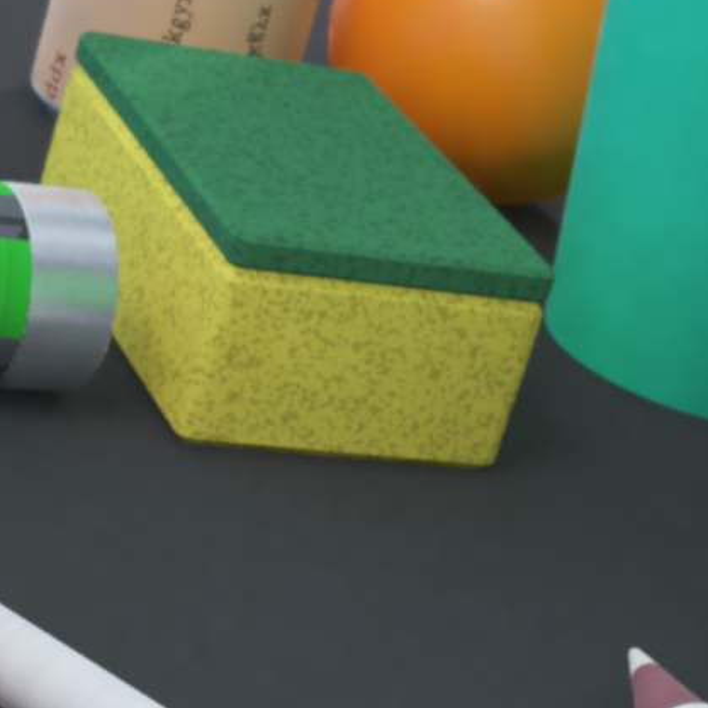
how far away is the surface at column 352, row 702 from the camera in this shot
41.1 cm

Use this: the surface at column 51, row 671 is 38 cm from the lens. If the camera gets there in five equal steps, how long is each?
7.6 cm

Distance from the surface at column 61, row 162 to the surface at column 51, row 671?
17.7 cm

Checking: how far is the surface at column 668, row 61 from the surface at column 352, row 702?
16.6 cm

